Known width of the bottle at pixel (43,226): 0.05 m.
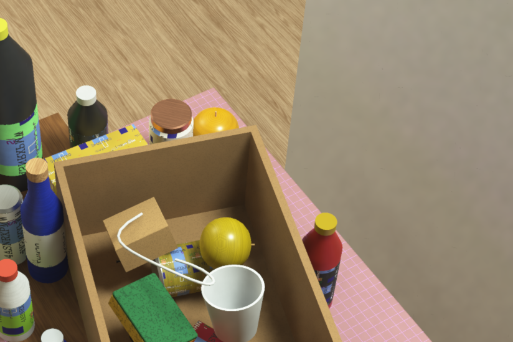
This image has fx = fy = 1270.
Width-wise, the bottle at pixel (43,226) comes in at 0.05 m.
